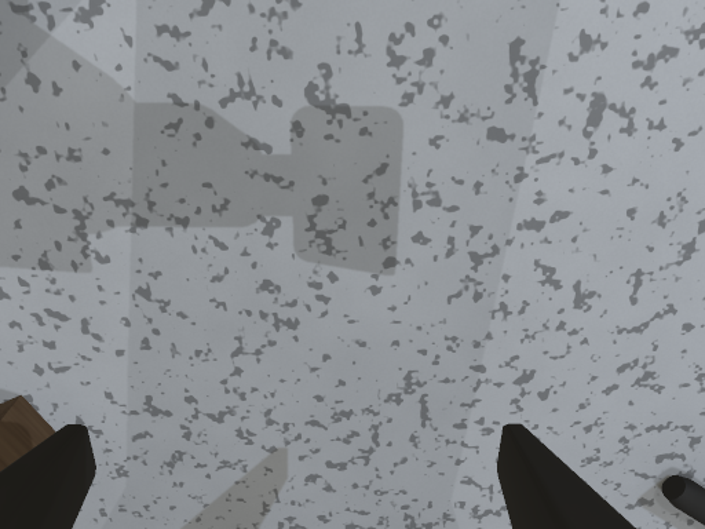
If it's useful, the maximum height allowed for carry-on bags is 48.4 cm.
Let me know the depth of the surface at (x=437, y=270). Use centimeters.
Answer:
19.1 cm
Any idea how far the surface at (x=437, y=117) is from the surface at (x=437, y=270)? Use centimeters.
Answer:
5.1 cm
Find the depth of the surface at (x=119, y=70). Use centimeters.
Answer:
16.1 cm
